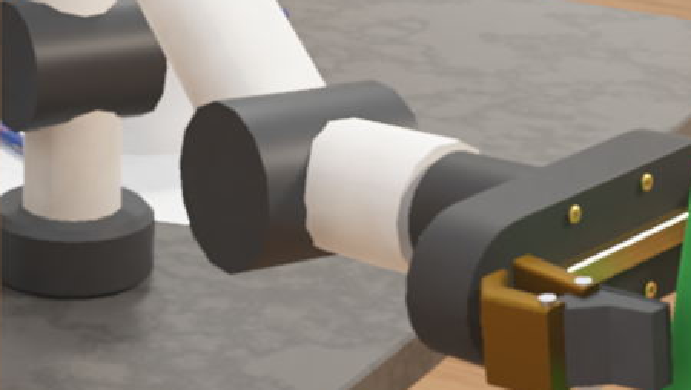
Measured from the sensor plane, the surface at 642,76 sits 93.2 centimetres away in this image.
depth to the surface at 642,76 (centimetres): 93.2
